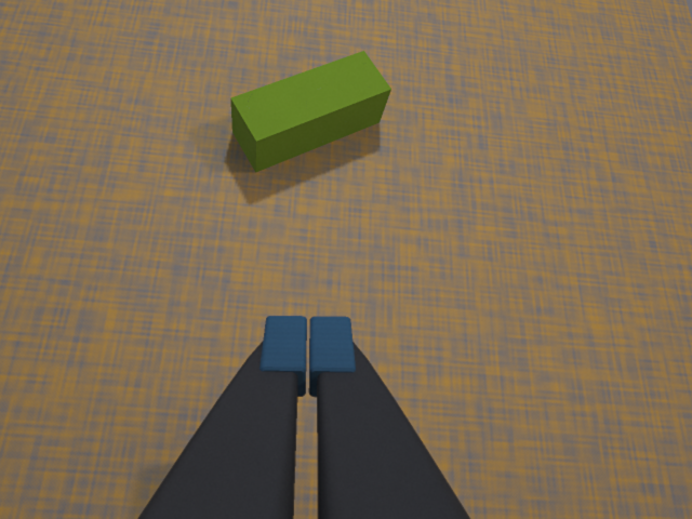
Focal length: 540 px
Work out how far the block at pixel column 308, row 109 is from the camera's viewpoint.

Approximately 31.6 cm.

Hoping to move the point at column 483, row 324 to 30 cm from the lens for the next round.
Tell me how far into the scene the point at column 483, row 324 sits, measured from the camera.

Approximately 31.7 cm.

